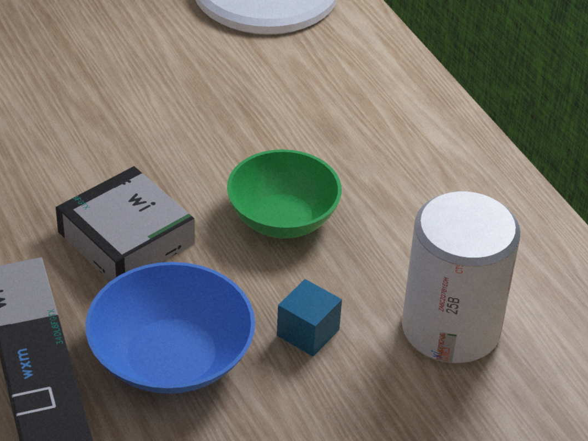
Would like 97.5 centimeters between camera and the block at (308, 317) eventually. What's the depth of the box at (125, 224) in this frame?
~115.1 centimeters
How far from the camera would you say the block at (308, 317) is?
~108.3 centimeters
